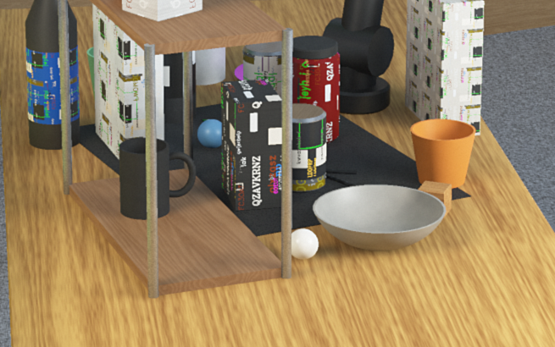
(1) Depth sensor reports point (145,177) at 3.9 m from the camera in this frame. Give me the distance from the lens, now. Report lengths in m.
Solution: 3.9 m
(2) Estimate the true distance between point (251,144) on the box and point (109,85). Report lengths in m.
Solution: about 0.39 m
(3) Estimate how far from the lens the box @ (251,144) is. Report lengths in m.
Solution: about 3.97 m
